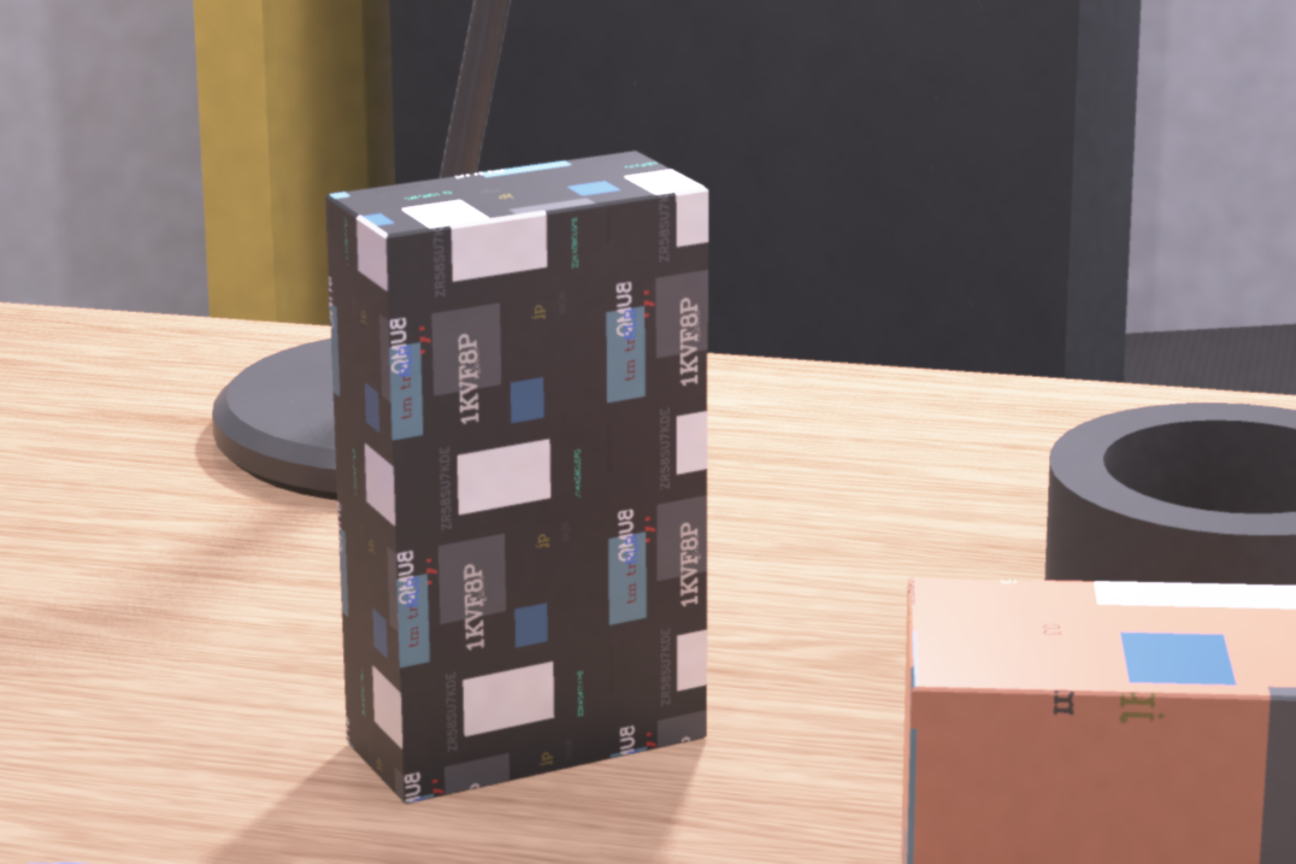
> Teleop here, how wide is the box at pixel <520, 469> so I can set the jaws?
9.8cm
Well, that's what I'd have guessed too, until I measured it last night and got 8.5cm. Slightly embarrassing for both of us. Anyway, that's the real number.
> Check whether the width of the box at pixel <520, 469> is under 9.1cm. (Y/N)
Y
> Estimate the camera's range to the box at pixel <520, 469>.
73cm
